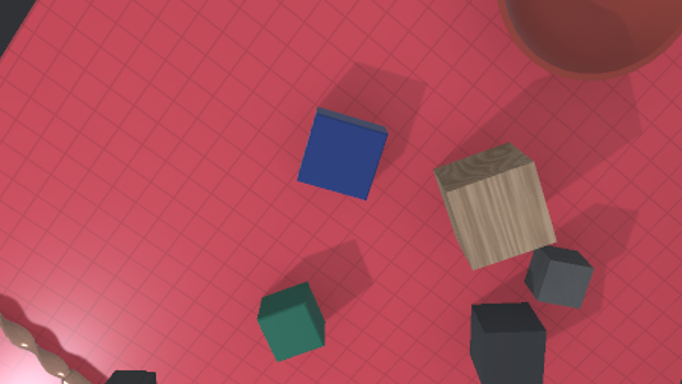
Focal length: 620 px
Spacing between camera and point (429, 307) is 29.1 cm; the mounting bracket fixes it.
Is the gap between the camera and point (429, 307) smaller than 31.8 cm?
Yes
